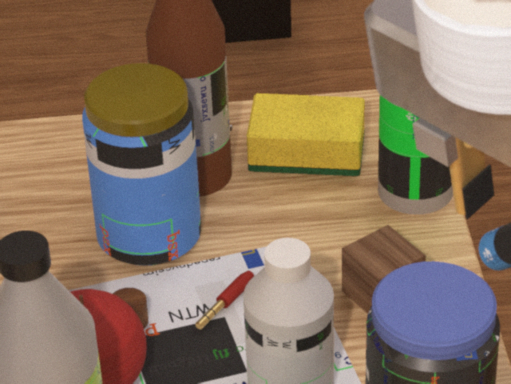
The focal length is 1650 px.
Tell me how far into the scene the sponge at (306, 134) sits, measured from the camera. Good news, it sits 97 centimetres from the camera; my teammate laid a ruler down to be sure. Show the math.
Depth = 97.0 cm (from the question)
There's nothing to calculate: the depth is 97.0 cm.
